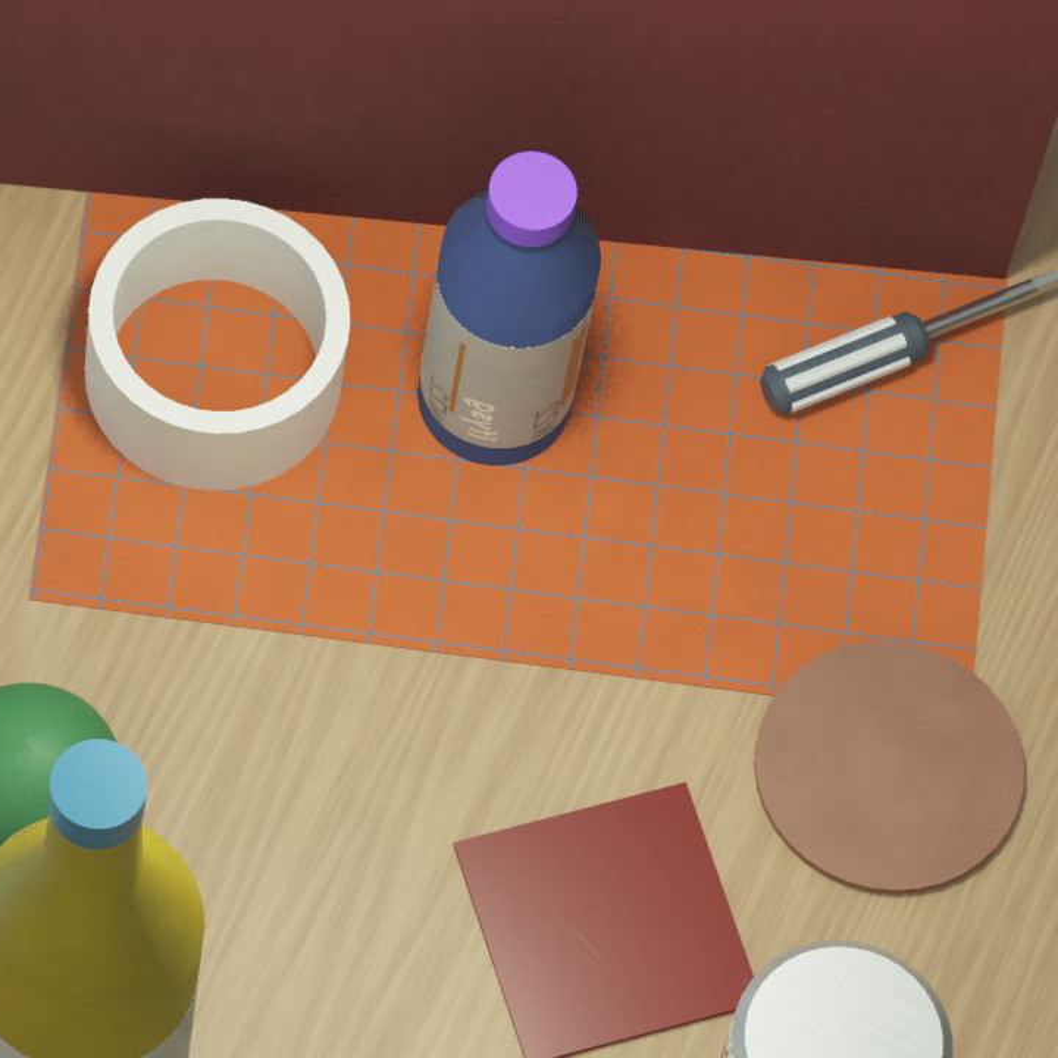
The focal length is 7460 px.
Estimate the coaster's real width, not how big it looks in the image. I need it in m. The coaster: about 0.09 metres.
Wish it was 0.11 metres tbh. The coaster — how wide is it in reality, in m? Roughly 0.09 metres.
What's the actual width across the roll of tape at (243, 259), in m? I'd estimate 0.09 metres.
